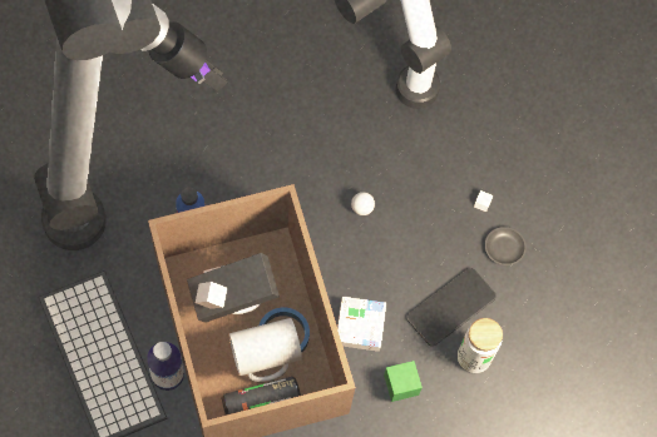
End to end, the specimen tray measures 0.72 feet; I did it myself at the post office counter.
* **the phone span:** 0.5 feet
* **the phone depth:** 8.3 feet
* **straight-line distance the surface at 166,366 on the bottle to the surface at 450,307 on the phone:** 1.8 feet
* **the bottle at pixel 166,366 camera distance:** 7.8 feet
